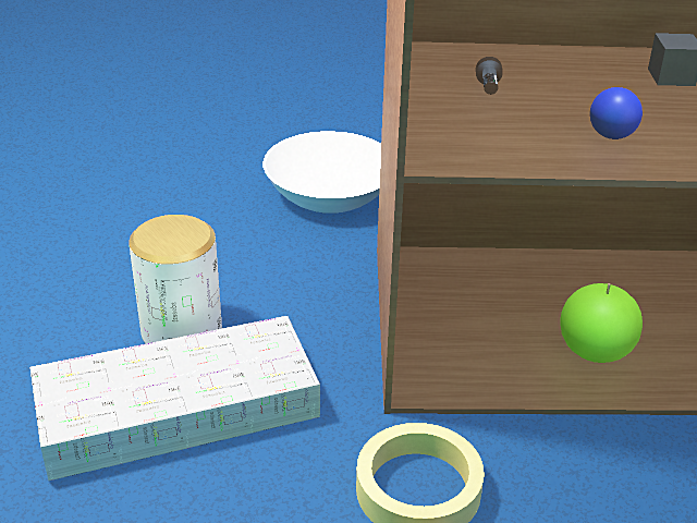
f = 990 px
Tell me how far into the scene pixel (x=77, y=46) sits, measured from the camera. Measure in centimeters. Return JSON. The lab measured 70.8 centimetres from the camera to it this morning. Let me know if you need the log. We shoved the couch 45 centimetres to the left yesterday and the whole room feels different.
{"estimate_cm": 70.8}
